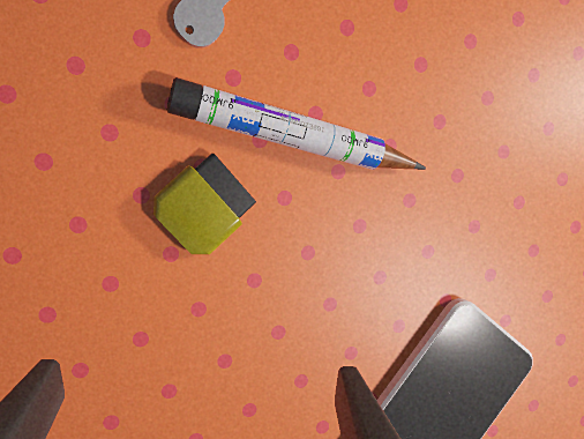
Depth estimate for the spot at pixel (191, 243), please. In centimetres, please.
Around 21.6 centimetres.
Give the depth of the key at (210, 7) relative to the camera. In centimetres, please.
That's 21.1 centimetres.
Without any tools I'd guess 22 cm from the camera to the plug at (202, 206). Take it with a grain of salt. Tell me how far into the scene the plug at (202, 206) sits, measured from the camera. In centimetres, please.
Maybe 21.5 centimetres.
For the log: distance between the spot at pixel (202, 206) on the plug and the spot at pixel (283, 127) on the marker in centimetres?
It comes to 5.2 centimetres.
